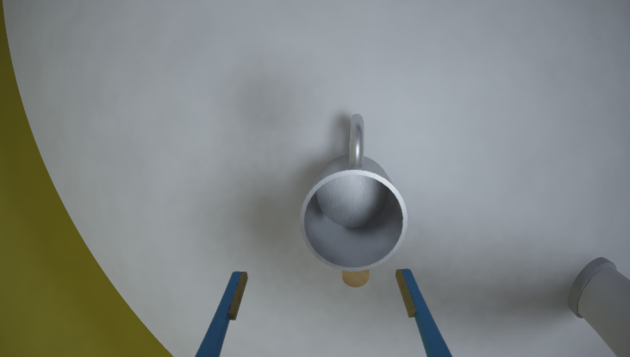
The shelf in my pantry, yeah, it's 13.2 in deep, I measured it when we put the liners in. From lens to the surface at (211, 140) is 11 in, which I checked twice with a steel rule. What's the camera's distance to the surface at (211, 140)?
11 in

